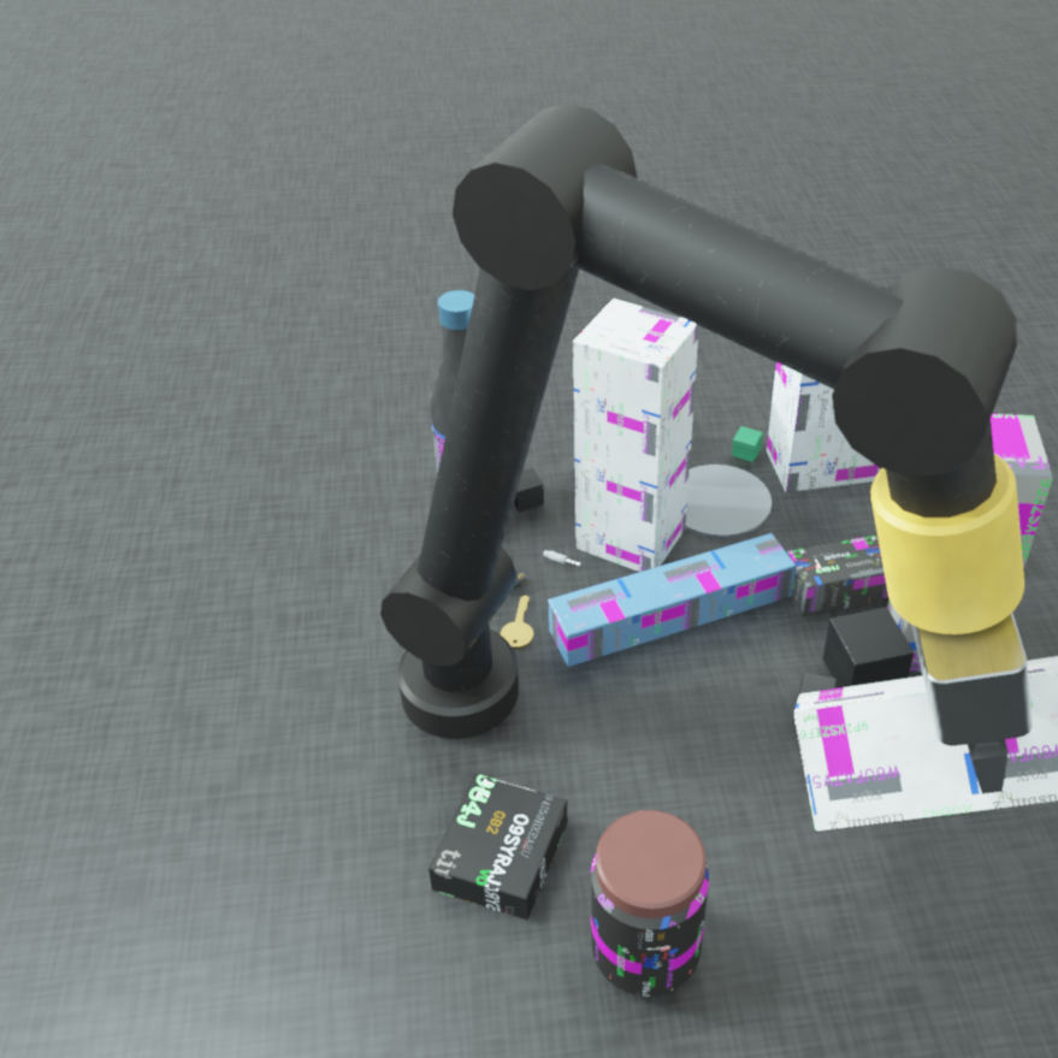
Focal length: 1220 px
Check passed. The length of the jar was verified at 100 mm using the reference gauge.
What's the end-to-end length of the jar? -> It's 100 mm.
